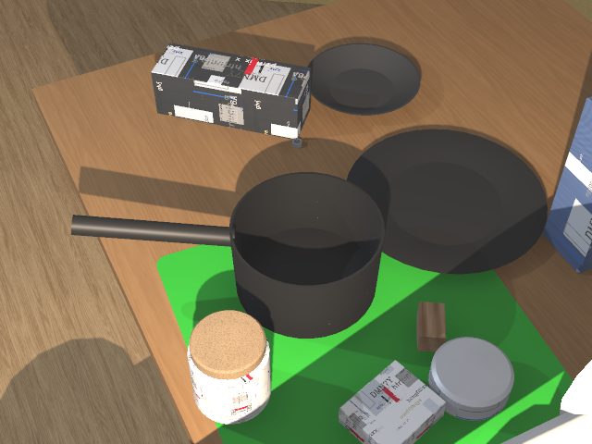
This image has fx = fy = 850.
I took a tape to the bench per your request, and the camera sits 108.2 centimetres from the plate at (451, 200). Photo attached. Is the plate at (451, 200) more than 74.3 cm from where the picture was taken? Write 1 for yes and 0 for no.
1
